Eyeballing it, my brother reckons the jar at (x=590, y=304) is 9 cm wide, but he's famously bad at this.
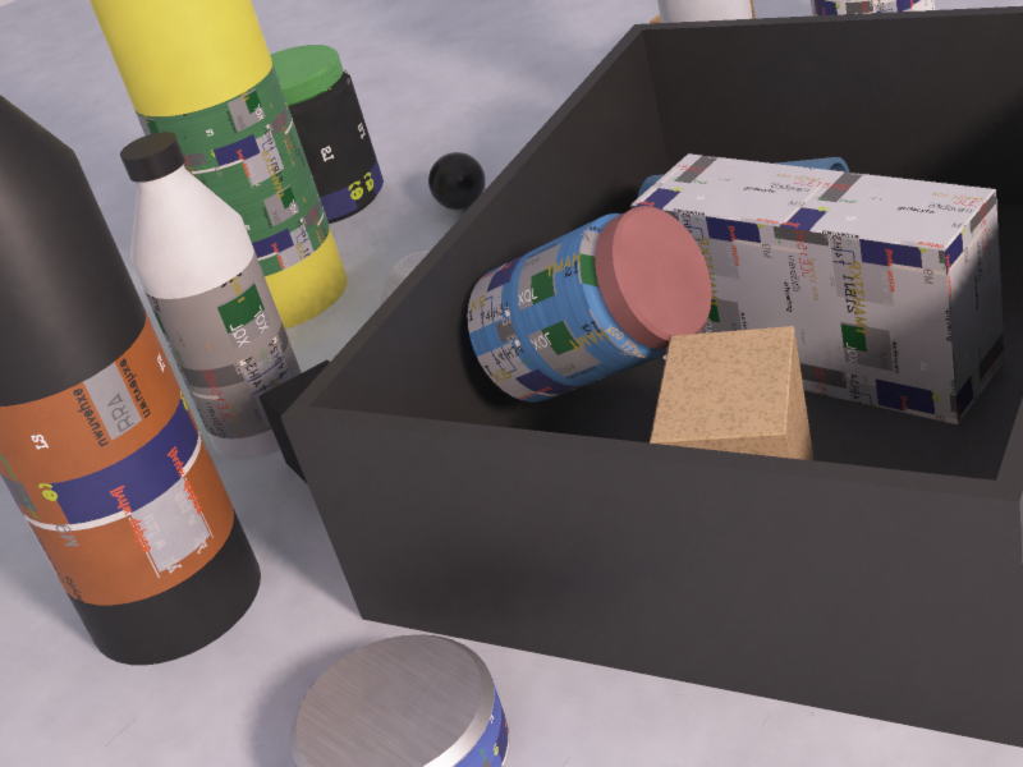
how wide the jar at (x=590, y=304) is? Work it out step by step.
Depth ~ 66.2 cm
Edge pixels: (557, 238), (621, 370)
Size in the image = sqrt((621 - 557)**2 + (370 - 238)**2) = 147 px
Focal length ~ 1430 px
Physical size = depth * size in the image / focal length = 66.2 * 147 / 1430 = 6.8 cm
